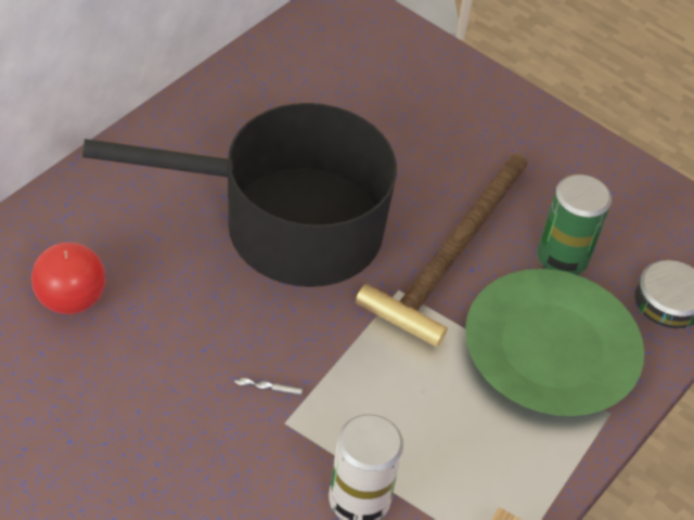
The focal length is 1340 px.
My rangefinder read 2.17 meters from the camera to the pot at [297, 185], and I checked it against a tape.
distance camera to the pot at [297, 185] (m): 2.17
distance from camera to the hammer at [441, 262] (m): 2.06
